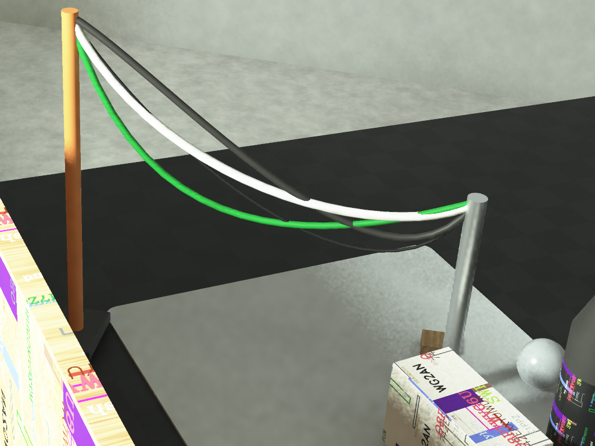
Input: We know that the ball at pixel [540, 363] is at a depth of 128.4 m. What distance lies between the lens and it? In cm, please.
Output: I think there's been a mix-up: it looks like 128.4 centimetres, not 128.4 m.
